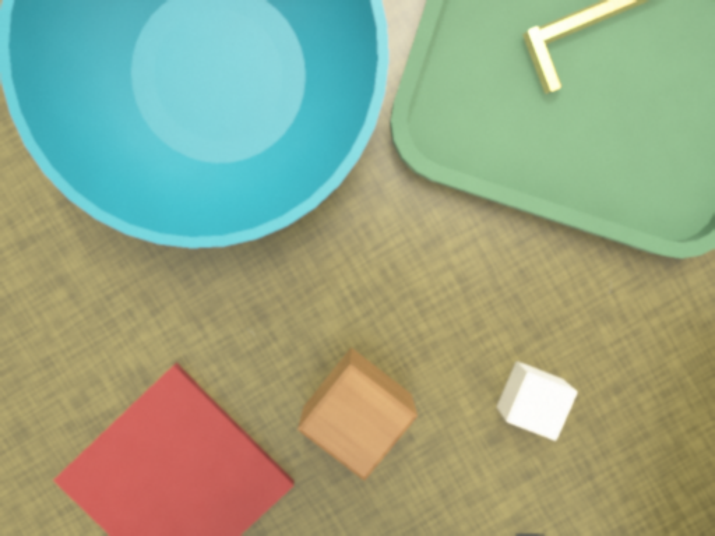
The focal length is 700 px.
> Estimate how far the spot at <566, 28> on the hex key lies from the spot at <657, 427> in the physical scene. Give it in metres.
About 0.14 m.
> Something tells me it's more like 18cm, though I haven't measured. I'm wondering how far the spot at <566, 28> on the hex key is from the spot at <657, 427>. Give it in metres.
About 0.14 m.
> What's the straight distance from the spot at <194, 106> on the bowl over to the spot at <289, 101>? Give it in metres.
About 0.031 m.
